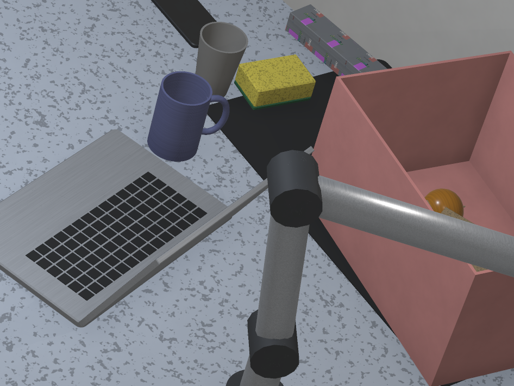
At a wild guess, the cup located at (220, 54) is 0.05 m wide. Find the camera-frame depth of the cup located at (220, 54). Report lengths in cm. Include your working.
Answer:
Physical size ≈ 6.4 cm
Edge pixels: (198, 49), (237, 66)
Apparent size = √((237 - 198)² + (66 - 49)²) = 43 px
Focal length ≈ 2160 px
Depth = focal length · physical size / apparent size = 2160 · 6.4 / 43 = 321.5 cm
